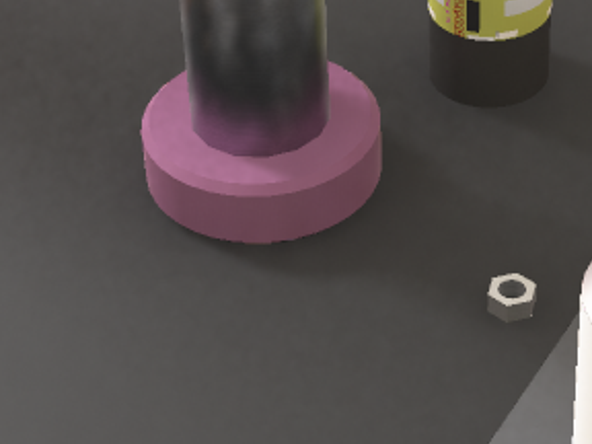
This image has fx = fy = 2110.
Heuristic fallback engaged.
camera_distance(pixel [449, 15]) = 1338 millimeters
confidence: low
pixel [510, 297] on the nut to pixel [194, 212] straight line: 150 millimeters
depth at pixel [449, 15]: 1017 millimeters
